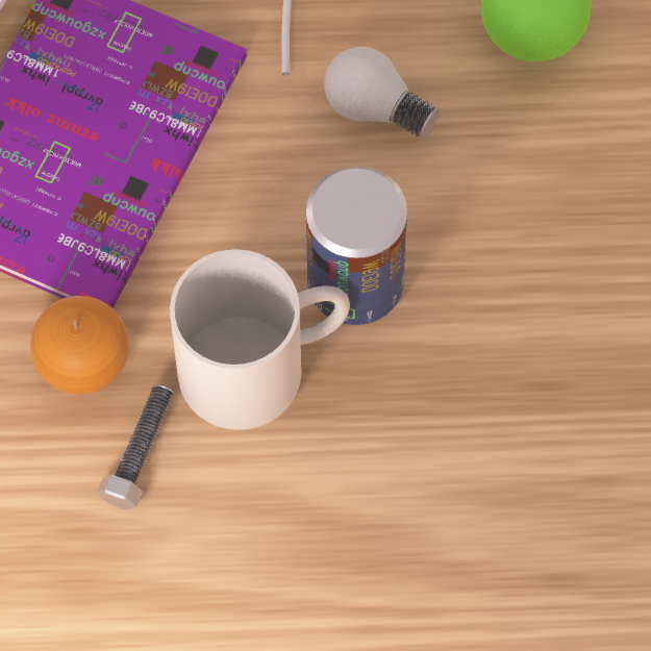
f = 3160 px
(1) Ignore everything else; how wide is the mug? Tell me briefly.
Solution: Width-wise, the mug comes in at 0.3 feet.
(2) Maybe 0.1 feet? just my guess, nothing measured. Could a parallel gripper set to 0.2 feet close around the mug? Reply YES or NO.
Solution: NO
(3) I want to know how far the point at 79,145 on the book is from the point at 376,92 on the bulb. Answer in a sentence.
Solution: The segment joining the point at 79,145 on the book and the point at 376,92 on the bulb has a length of 0.7 feet.
